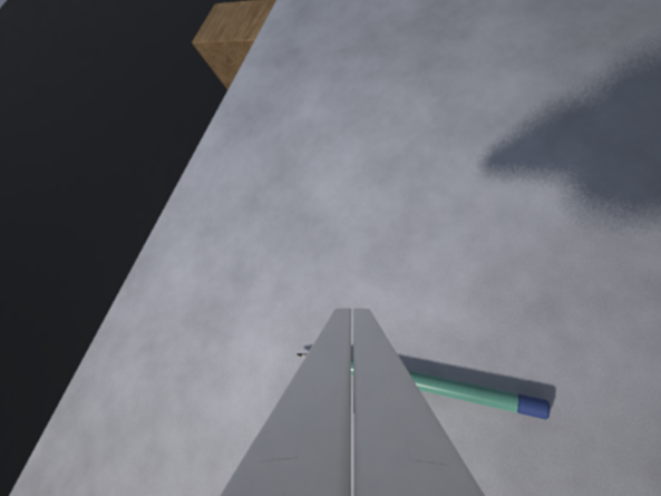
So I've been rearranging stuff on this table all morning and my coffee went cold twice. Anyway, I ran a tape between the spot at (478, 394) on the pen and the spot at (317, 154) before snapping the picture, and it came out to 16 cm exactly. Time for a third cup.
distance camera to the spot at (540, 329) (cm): 15
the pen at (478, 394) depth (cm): 14
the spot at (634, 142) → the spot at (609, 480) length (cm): 15
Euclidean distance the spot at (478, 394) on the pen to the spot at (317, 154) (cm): 16
